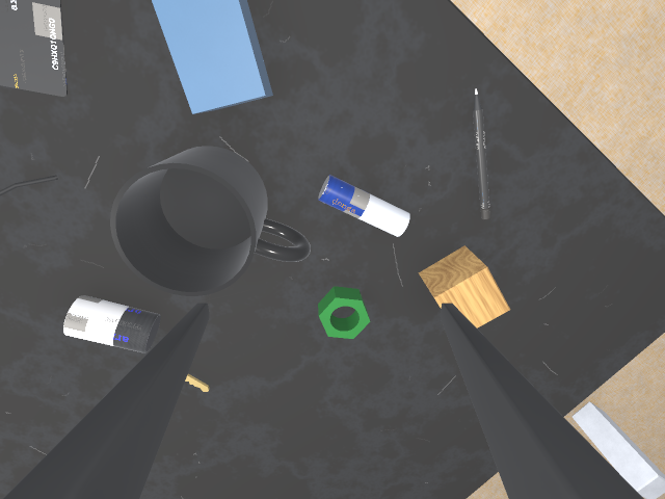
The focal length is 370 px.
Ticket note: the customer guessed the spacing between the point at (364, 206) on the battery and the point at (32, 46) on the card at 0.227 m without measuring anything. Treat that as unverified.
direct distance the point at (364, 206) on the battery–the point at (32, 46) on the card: 0.243 m
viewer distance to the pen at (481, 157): 0.284 m
